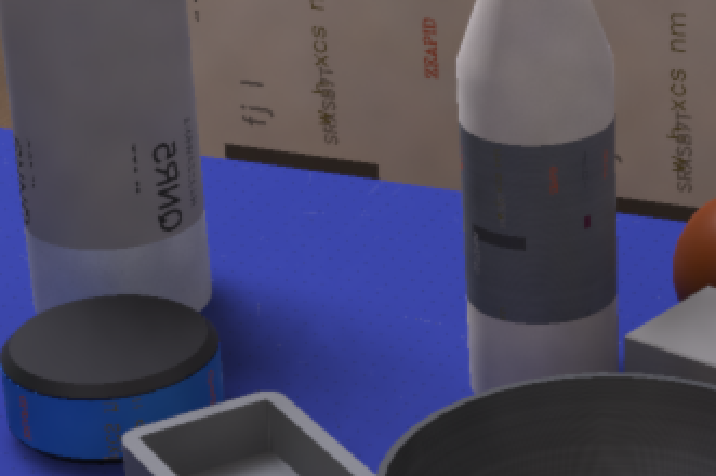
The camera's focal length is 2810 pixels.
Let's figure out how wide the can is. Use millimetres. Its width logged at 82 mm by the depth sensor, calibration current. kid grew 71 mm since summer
82 mm
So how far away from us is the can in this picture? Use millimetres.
1068 mm
